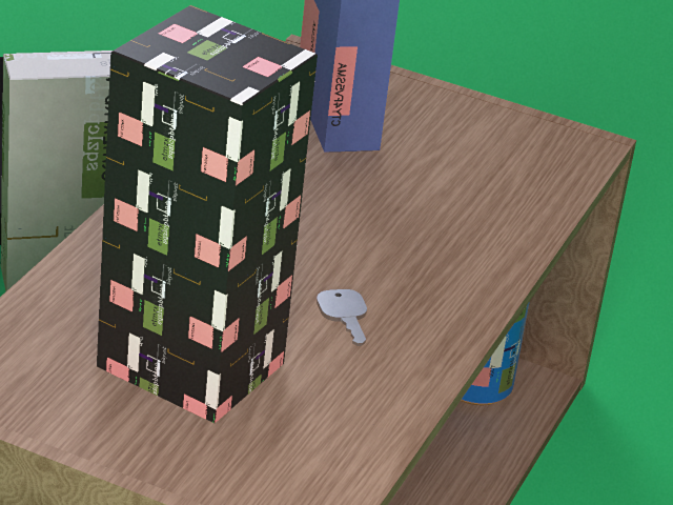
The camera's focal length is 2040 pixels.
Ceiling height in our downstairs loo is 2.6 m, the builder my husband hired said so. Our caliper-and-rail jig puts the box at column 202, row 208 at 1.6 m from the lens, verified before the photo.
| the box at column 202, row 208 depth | 1.6 m |
